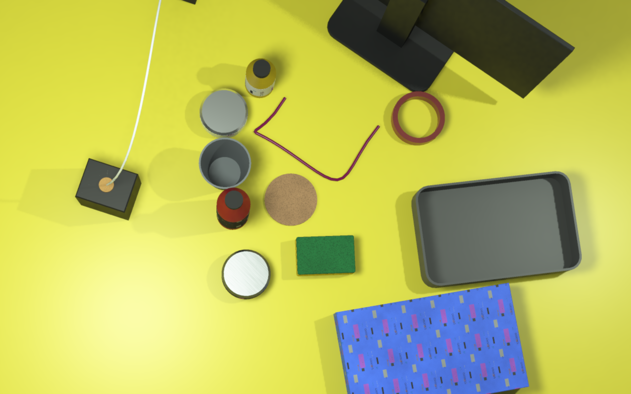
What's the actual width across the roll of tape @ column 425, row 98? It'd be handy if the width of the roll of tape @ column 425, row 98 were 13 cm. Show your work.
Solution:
Distance ≈ 230.1 cm
Opposite edges: (397, 101), (438, 135)
Apparent size = √((438 − 397)² + (135 − 101)²) = 53 px
Focal length ≈ 1290 px
Physical size = distance × apparent size / focal length = 230.1 × 53 / 1290 = 9.5 cm
